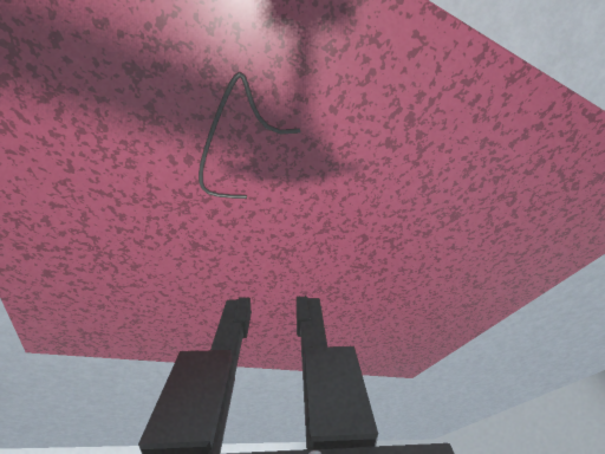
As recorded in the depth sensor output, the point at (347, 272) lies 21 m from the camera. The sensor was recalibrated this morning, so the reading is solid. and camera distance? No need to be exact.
That 21 m doesn't fit this picture. I'd estimate 21 inches.
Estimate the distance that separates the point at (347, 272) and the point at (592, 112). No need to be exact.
~16 inches
